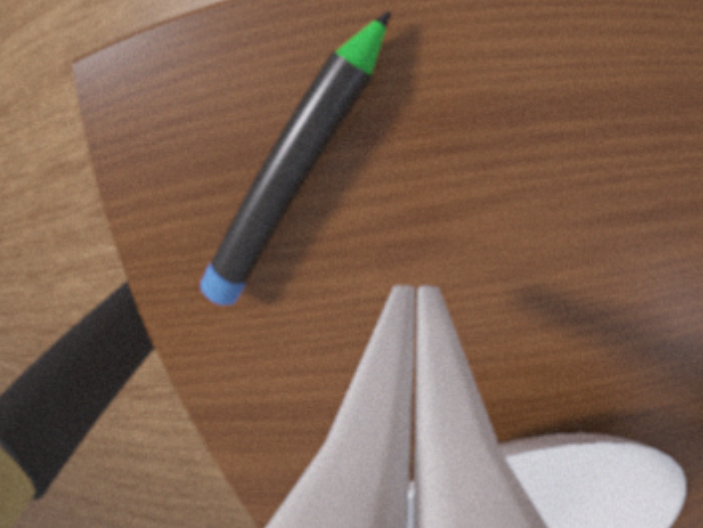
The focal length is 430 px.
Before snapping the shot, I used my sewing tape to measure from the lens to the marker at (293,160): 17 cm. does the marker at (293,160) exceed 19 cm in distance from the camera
no
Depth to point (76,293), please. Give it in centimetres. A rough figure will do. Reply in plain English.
160 cm from the camera.
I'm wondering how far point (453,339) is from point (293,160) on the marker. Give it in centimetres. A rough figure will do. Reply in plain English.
I get 10 cm.
